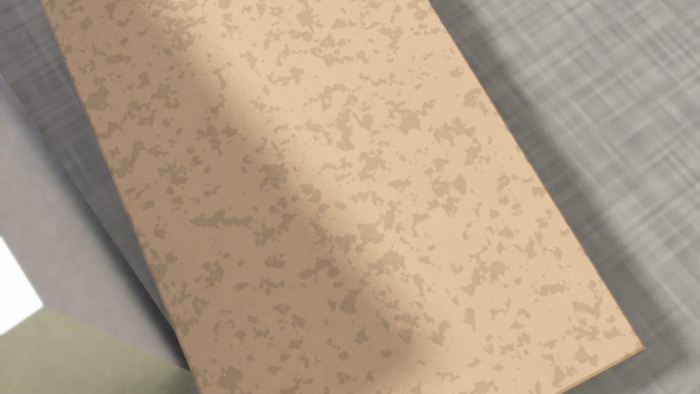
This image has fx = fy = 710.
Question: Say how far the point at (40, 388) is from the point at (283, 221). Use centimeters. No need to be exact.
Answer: 8

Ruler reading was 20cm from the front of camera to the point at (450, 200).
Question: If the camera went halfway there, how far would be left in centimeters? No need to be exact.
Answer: 10

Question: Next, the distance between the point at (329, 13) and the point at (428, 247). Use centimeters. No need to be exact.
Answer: 8

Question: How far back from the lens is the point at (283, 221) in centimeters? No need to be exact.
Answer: 20

